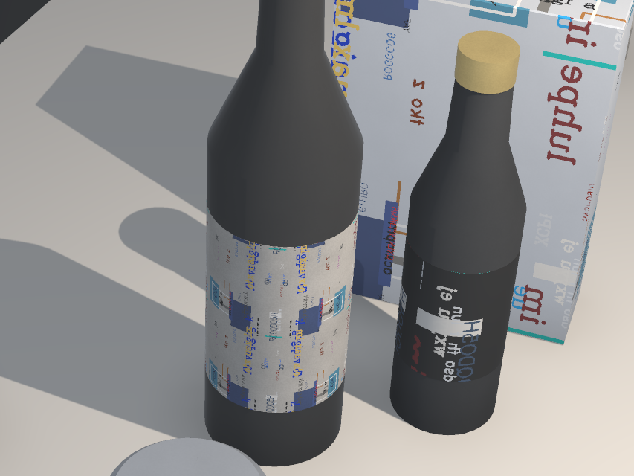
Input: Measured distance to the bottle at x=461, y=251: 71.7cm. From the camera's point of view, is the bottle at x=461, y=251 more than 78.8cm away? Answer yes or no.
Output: no
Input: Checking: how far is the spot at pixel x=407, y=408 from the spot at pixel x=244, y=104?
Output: From the spot at pixel x=407, y=408 to the spot at pixel x=244, y=104 it is 19.7cm.
